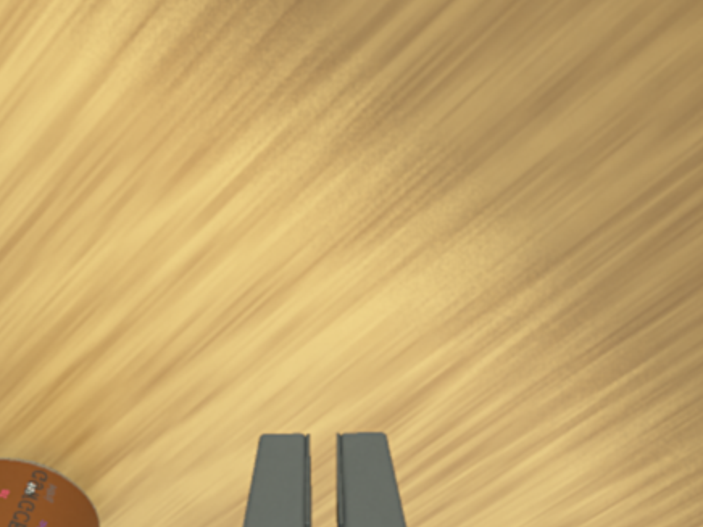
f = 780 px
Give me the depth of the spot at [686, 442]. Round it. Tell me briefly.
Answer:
It's about 34 centimeters away.
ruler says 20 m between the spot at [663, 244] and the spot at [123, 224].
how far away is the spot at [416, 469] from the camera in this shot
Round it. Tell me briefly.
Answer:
Somewhere near 34 centimeters.
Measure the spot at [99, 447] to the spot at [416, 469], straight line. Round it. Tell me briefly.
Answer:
About 14 centimeters.
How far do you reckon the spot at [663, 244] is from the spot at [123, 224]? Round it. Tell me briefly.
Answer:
20 m can't be right. It looks like about 20 centimeters.
